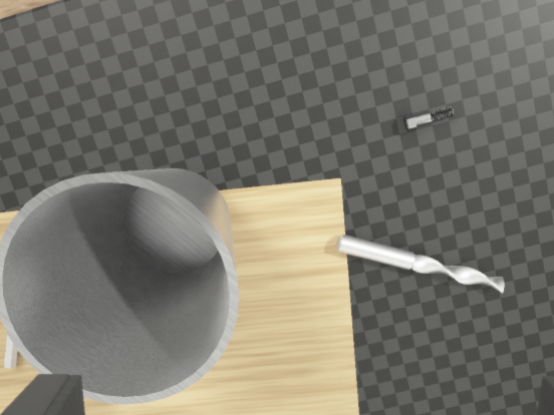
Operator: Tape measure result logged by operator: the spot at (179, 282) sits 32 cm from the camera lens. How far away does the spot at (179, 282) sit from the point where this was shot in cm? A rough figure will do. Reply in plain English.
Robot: Measured from the camera, the spot at (179, 282) is 32 cm away.
